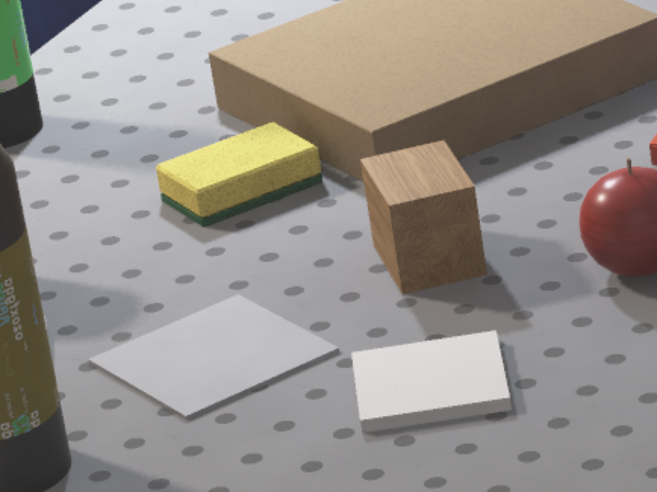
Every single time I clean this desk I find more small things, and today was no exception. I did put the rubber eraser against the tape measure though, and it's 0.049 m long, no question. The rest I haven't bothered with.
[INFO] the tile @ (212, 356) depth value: 2.4 m.
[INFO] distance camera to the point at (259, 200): 2.6 m.
